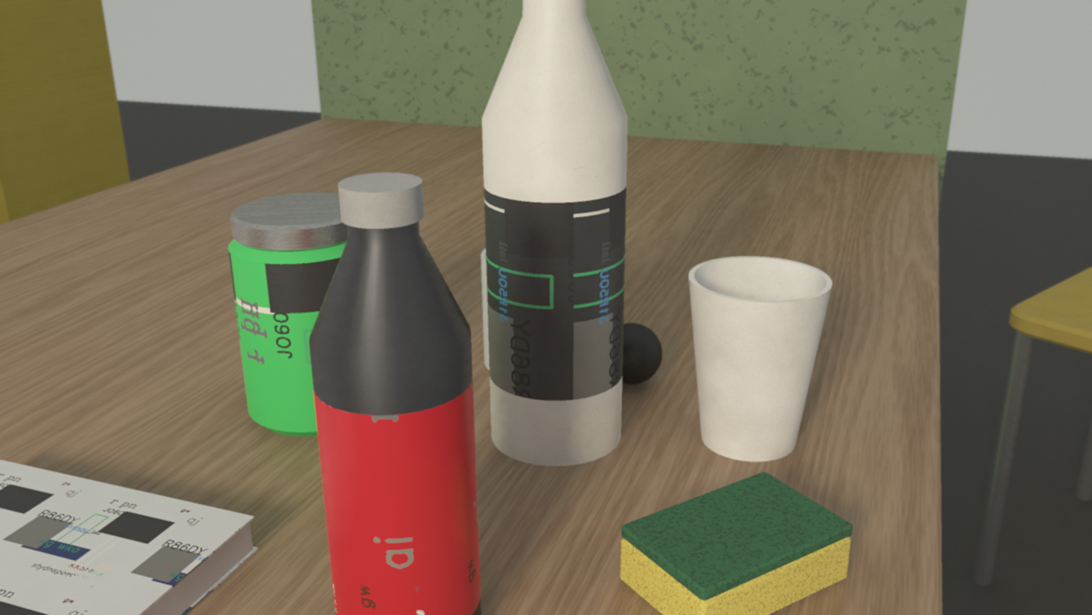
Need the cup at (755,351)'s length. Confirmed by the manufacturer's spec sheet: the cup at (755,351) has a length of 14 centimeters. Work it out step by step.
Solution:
Physical span = 14.0 cm (as stated)
No estimate is needed, so the answer is 14.0 cm.
